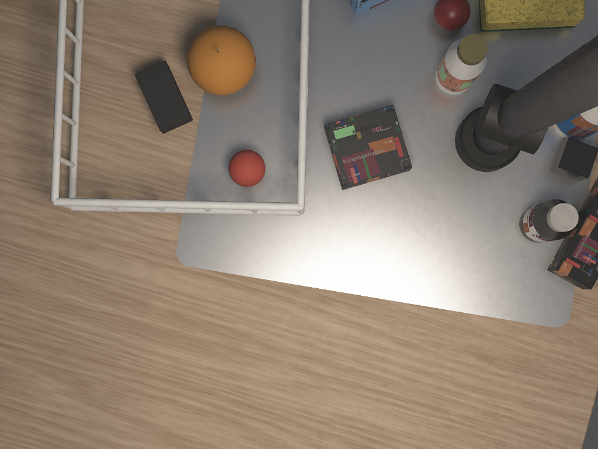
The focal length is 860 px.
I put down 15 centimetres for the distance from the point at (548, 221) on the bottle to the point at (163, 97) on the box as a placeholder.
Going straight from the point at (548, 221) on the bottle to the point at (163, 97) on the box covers 45.4 centimetres.
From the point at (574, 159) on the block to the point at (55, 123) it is 58.1 centimetres.
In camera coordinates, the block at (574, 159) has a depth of 97.8 centimetres.
